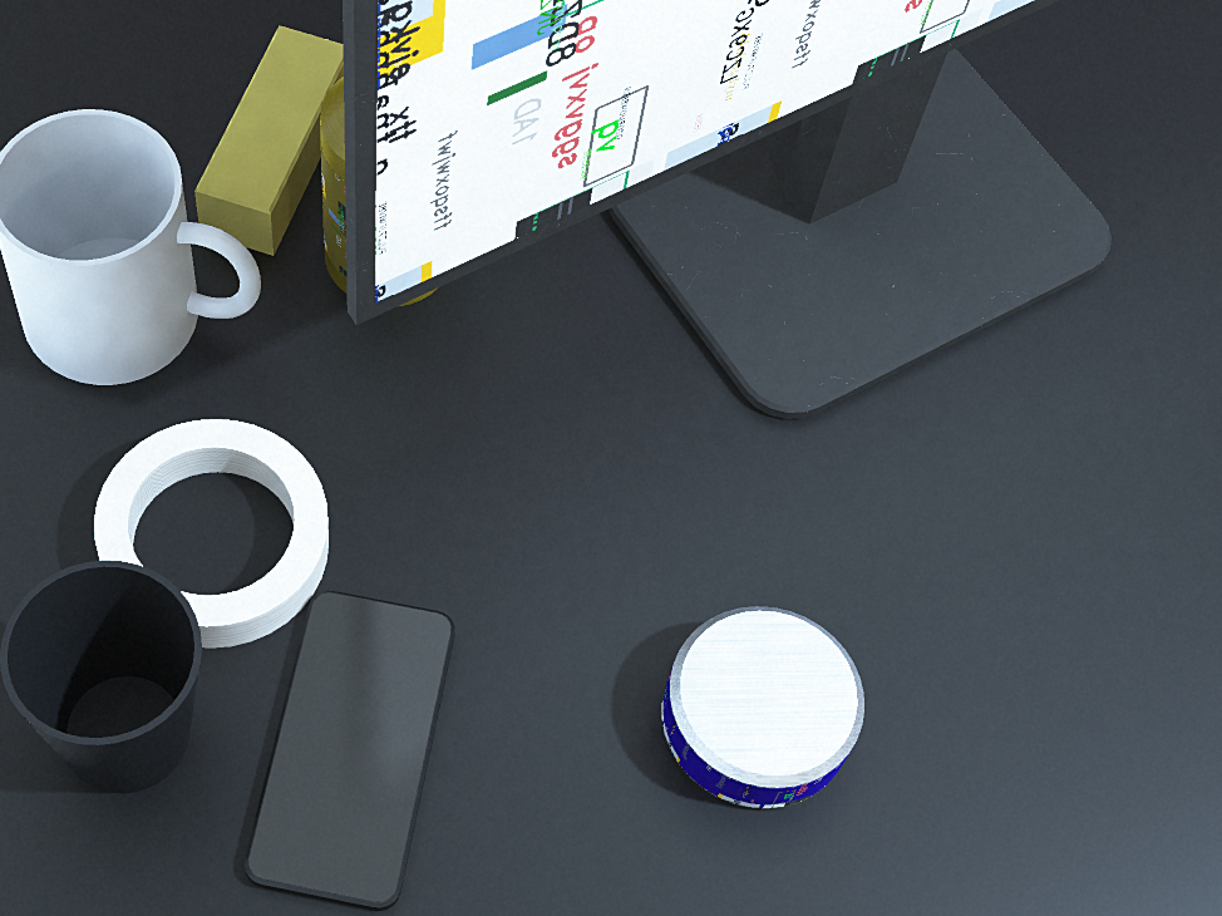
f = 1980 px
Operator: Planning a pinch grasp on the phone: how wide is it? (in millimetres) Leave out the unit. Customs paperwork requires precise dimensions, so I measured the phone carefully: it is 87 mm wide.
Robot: 87
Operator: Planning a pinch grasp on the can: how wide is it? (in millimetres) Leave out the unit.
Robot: 107
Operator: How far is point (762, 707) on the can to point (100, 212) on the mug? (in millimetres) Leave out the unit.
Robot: 516
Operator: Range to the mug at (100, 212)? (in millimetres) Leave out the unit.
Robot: 1251
